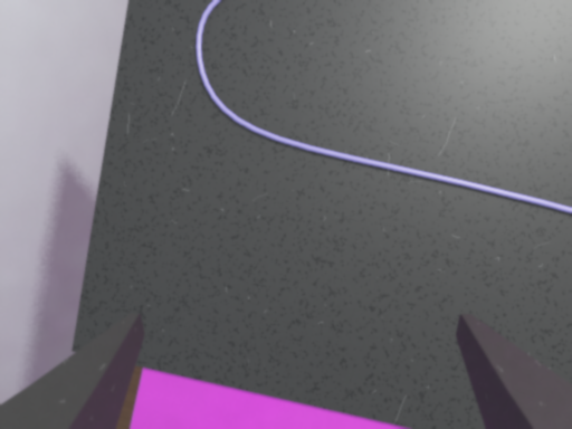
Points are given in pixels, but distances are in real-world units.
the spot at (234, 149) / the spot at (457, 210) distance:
17.8 cm
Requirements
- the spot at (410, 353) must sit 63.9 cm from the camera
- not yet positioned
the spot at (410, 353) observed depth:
35.9 cm
